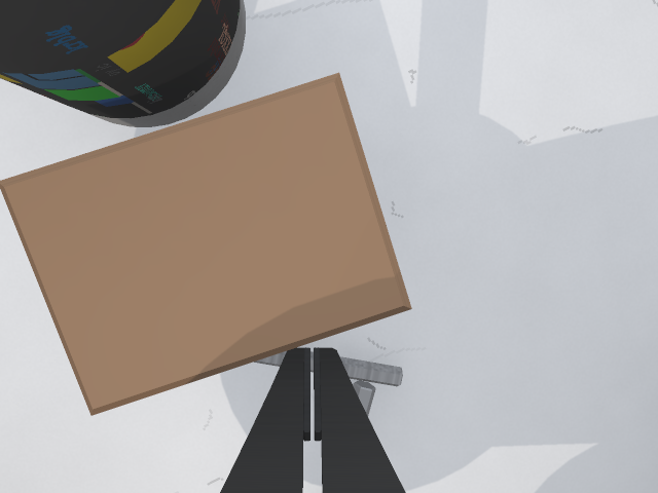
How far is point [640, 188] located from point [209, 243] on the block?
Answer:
4.8 inches.
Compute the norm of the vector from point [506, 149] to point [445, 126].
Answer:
0.7 inches.
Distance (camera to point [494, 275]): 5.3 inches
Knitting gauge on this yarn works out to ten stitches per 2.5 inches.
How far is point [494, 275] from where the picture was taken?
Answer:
5.3 inches.
